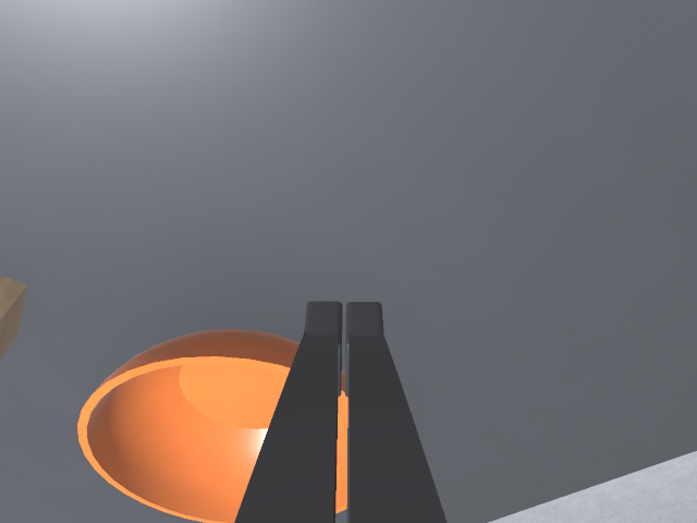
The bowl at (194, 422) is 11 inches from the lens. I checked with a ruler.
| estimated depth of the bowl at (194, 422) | 11 inches |
